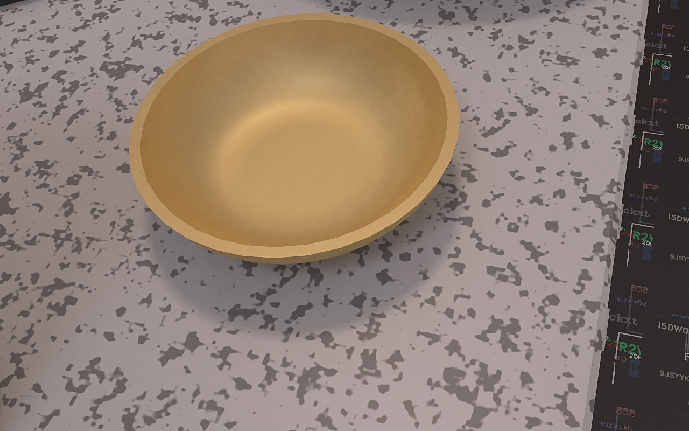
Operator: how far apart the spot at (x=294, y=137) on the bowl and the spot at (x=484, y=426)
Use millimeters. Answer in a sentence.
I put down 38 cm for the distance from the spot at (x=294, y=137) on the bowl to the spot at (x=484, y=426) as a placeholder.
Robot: The direct distance between the spot at (x=294, y=137) on the bowl and the spot at (x=484, y=426) works out to 97 millimetres.
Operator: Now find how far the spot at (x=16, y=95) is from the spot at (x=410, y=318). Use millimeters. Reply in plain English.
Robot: Straight-line distance, the spot at (x=410, y=318) to the spot at (x=16, y=95): 150 millimetres.
